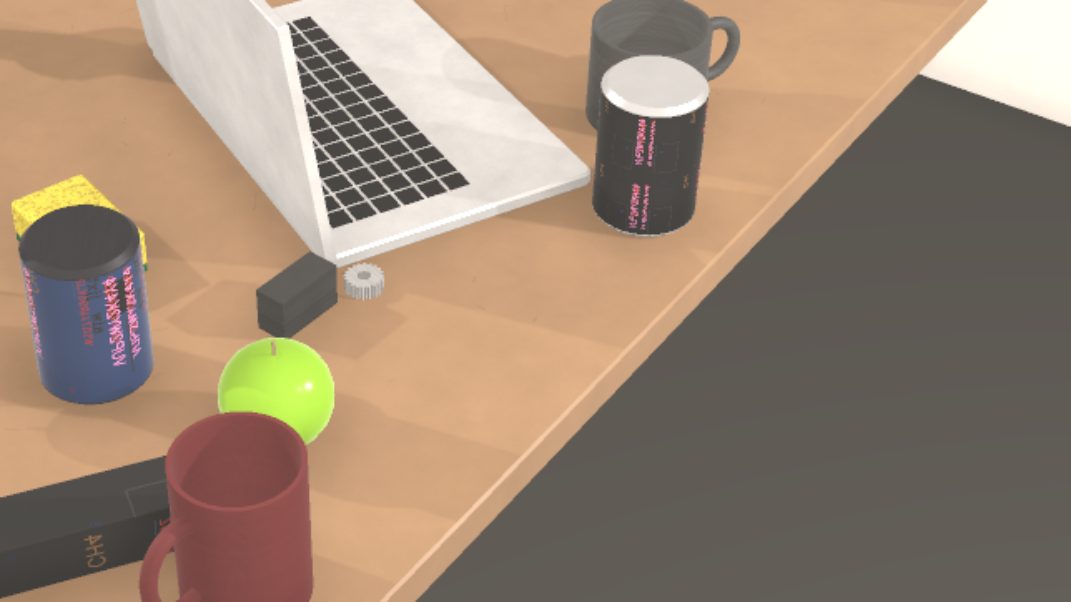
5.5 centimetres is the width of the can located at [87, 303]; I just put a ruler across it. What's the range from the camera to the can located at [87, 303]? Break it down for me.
Physical span ≈ 5.5 cm (given)
Opposite edges: (28, 314), (145, 295)
Span in pixels = √((145 - 28)² + (314 - 295)²) = 119 px
Focal length ≈ 1890 px
Depth = focal length × physical span / span in pixels = 1890 × 5.5 / 119 = 87.4 cm
